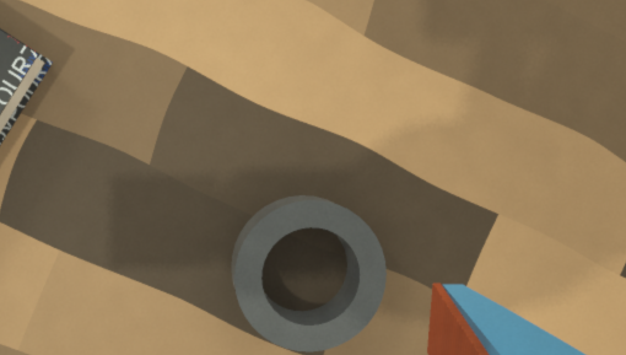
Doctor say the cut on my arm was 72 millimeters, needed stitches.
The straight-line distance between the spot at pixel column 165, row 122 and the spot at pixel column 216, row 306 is 66 millimeters.
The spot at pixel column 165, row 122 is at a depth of 232 millimeters.
